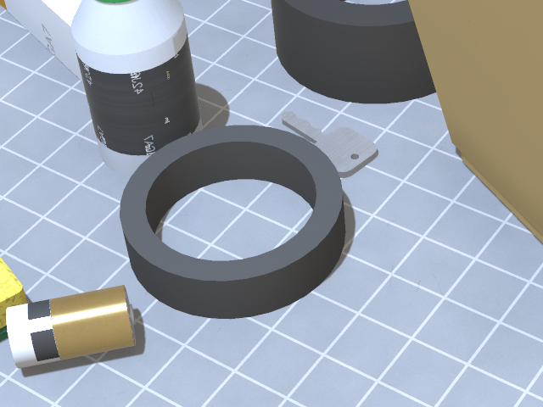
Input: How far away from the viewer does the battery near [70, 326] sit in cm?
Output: Maybe 55.8cm.
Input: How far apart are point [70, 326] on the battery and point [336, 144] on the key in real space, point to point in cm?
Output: Close to 16.7cm.
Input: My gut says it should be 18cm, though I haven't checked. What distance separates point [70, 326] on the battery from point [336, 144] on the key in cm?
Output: It comes to 16.7cm.
